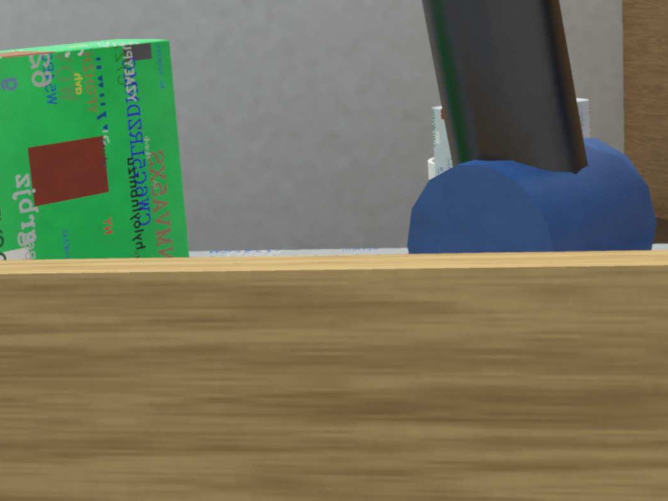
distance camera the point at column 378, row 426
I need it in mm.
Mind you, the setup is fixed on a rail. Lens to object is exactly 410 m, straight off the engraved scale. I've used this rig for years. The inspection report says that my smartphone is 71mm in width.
410 m can't be right. It looks like about 413mm.
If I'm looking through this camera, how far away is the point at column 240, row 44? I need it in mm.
4119mm
